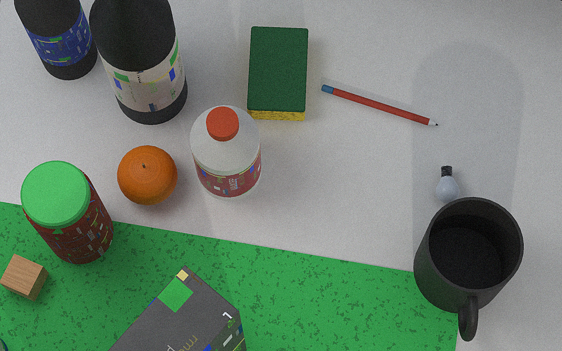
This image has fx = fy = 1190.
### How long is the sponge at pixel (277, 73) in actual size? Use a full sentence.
Along its longest axis, the sponge at pixel (277, 73) measures 9.8 cm.

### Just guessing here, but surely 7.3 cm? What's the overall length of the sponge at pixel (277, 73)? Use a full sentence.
The overall length of the sponge at pixel (277, 73) works out to 9.8 cm.

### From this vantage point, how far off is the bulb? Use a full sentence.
In camera coordinates, the bulb has a depth of 120.8 cm.

